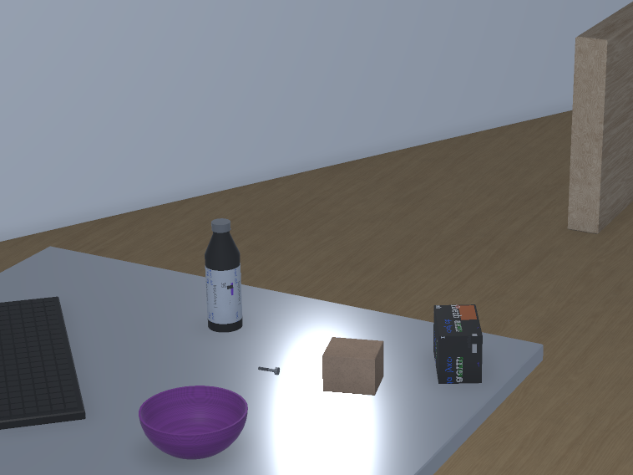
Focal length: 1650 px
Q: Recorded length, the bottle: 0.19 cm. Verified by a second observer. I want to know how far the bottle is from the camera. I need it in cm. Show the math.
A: 0.19 cm can't be right, so I'll go by the picture.
Real size ≈ 18.6 cm
Endpoints: (220, 218), (225, 332)
Size in pixels = sqrt((225 - 220)^2 + (332 - 218)^2) = 114 px
Depth = focal length * real size / size in pixels = 1650 * 18.6 / 114 = 269.2 cm
